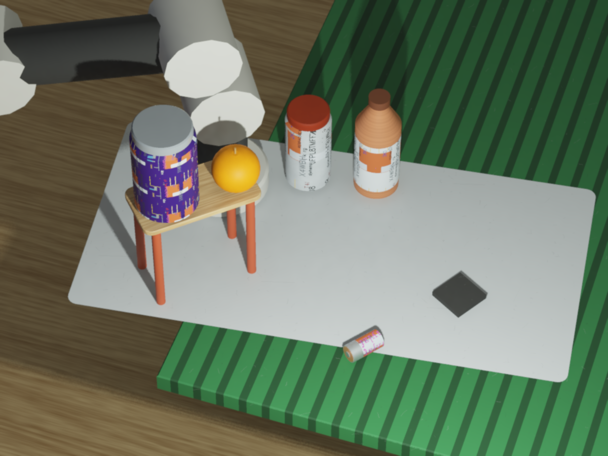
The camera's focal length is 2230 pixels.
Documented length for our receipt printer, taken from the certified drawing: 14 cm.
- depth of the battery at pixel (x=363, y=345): 298 cm
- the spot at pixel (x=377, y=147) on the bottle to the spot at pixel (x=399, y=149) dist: 4 cm
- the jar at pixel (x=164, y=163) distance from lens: 284 cm
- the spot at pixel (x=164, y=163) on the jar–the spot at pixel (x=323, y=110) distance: 34 cm
